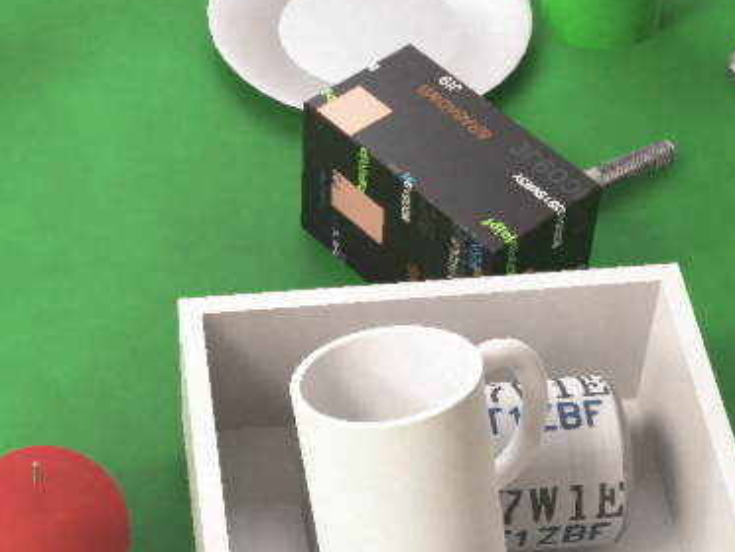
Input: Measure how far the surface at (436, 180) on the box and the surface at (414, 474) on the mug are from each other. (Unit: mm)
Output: Somewhere around 206 mm.
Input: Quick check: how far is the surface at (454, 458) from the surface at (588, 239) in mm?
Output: About 218 mm.
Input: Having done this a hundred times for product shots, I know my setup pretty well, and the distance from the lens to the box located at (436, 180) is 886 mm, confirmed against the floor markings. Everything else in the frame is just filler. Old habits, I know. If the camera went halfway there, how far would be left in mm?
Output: That comes to 443 mm.
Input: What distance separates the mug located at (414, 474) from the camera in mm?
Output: Depth: 710 mm.
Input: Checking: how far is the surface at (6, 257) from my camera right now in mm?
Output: 951 mm from the camera.
